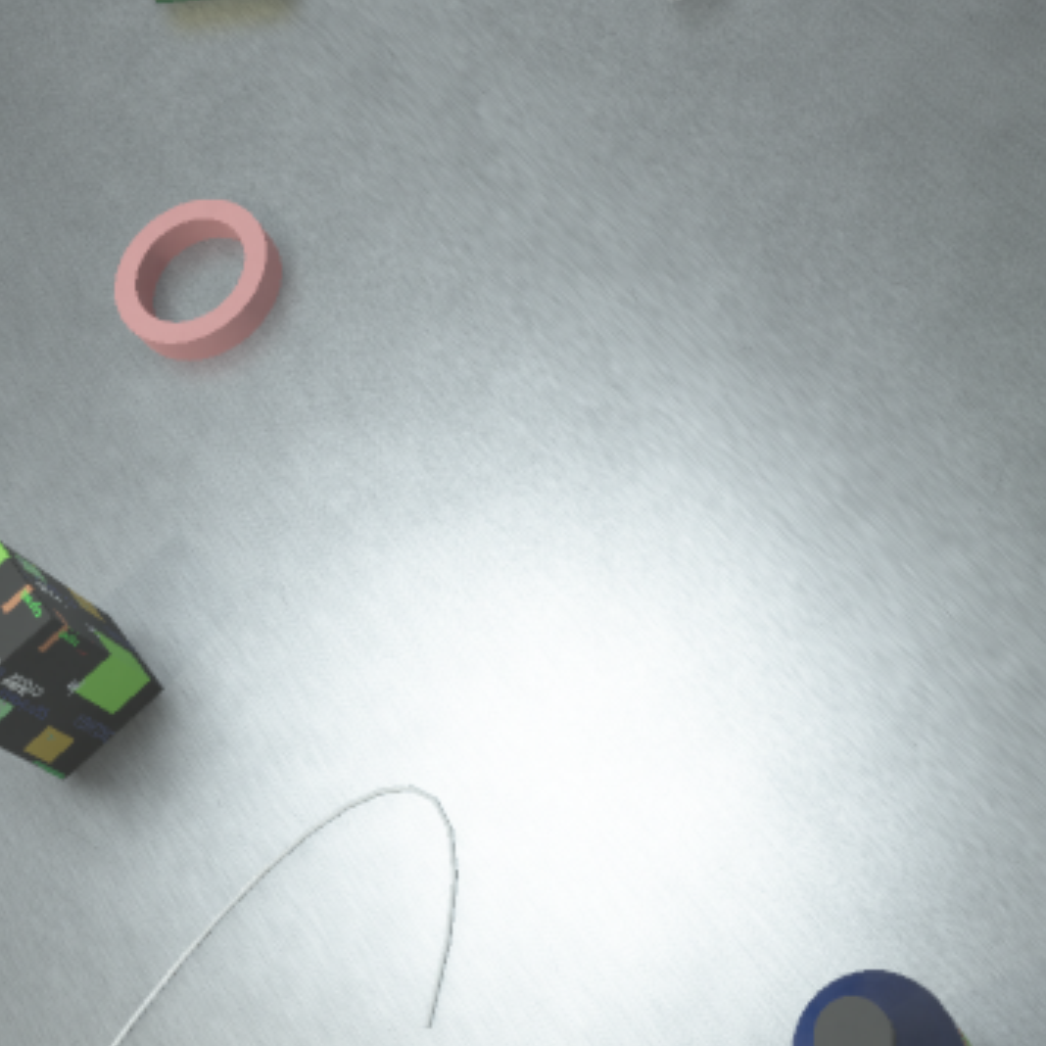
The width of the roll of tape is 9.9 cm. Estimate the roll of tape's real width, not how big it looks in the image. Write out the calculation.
True span = 9.9 cm (as stated)
No estimate is needed, so the answer is 9.9 cm.
